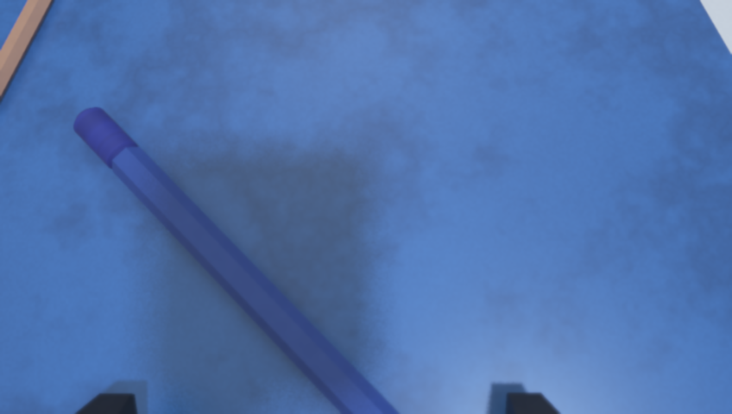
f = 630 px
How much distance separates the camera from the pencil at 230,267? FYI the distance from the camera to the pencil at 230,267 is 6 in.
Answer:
6 in
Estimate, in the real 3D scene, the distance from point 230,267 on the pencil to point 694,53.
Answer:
5 in
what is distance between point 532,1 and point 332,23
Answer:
2 in
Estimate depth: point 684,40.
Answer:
7 in
